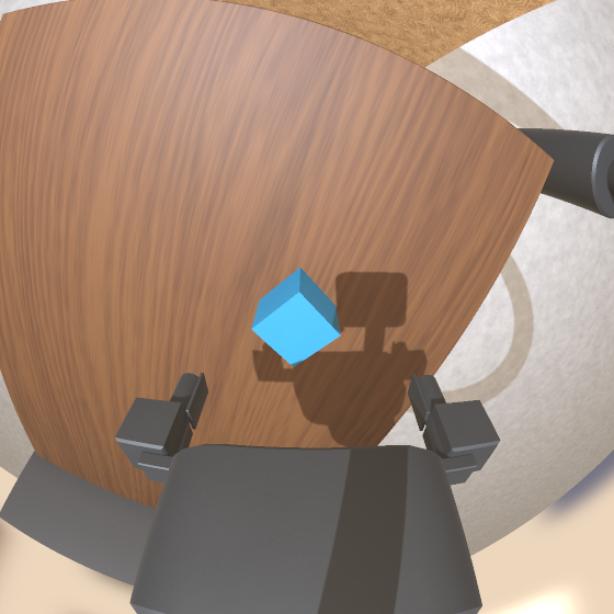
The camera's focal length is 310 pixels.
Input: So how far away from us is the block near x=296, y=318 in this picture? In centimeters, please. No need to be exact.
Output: 22cm
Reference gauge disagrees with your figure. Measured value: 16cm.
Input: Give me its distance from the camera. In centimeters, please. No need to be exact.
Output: 16cm
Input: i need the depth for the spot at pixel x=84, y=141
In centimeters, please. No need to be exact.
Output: 14cm
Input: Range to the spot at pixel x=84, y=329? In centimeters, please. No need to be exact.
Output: 20cm
